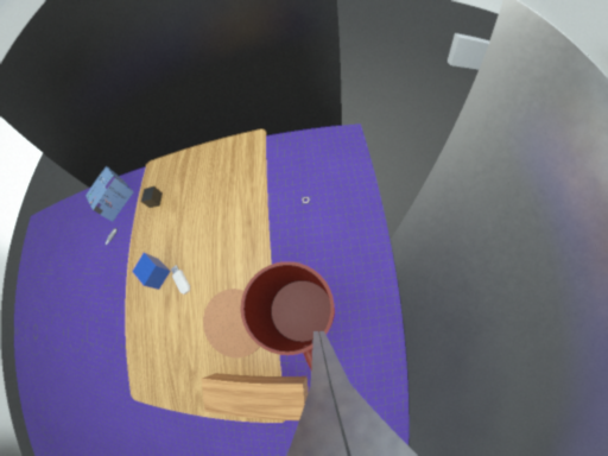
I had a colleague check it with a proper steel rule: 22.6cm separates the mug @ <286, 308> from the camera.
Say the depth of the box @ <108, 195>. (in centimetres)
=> 27.8cm.
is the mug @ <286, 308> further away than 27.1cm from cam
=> No.
